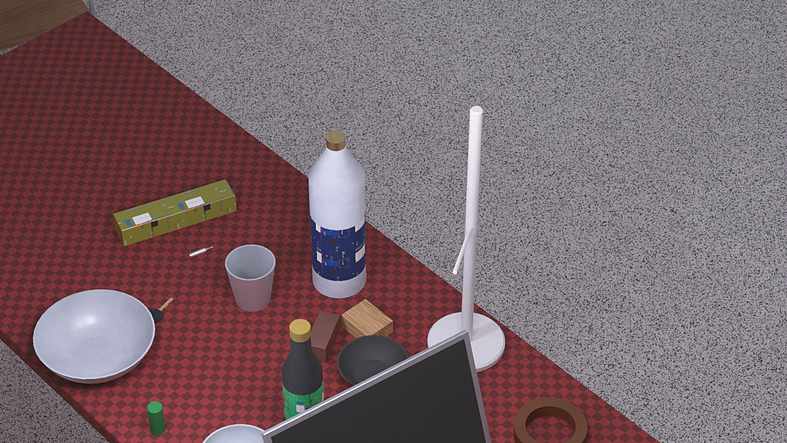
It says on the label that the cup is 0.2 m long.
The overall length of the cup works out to 0.2 m.
